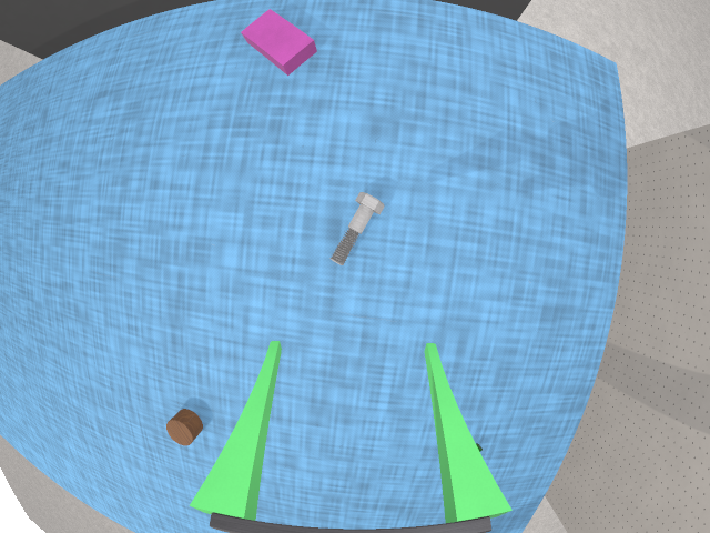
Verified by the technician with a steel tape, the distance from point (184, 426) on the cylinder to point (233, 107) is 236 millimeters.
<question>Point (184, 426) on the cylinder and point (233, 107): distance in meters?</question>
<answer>It's 0.236 m.</answer>
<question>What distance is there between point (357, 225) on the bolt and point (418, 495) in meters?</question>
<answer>It comes to 0.225 m.</answer>
